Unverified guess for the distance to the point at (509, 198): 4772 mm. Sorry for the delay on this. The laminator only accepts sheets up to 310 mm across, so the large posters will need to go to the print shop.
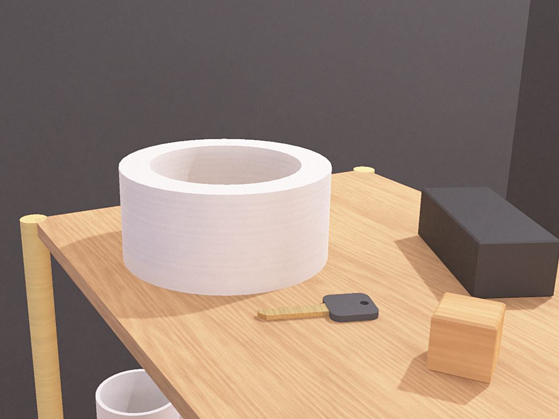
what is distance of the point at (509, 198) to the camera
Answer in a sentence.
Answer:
The point at (509, 198) sits about 3793 mm away.
